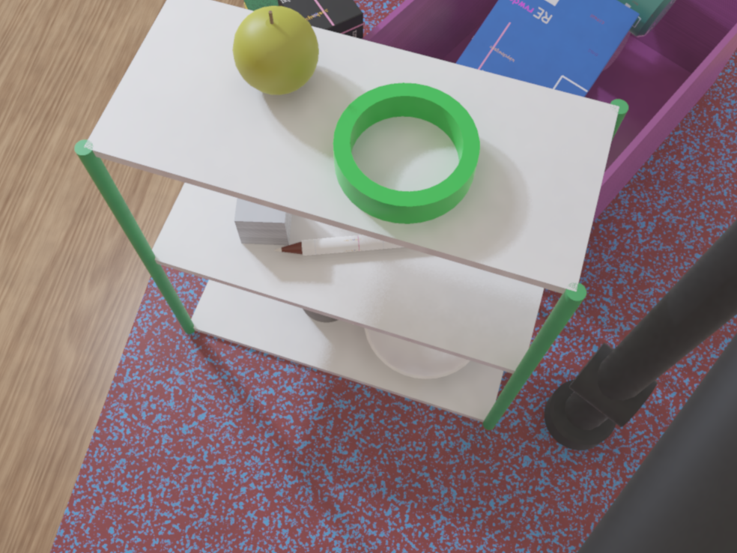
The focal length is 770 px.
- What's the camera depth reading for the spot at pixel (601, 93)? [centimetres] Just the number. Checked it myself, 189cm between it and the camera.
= 189
